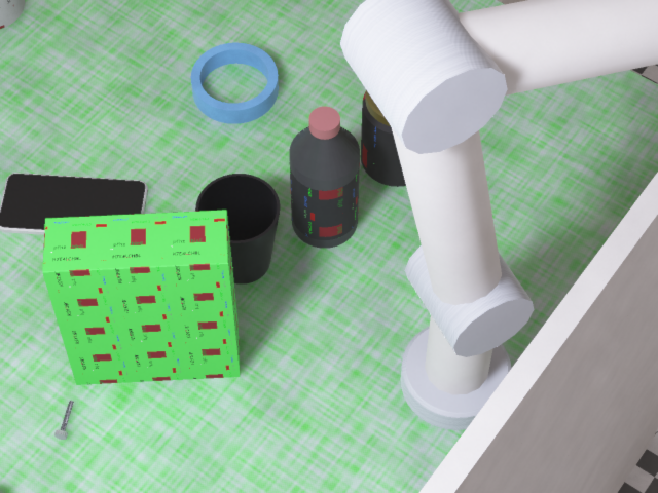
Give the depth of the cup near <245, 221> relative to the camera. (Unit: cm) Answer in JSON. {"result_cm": 155.6}
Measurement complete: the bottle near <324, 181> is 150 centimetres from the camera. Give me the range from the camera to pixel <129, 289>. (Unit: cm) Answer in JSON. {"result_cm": 136.5}
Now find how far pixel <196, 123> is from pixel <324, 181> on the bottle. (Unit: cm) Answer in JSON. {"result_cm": 25.2}
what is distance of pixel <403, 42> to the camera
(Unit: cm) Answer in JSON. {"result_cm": 101.2}
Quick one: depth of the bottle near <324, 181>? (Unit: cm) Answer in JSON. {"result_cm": 150}
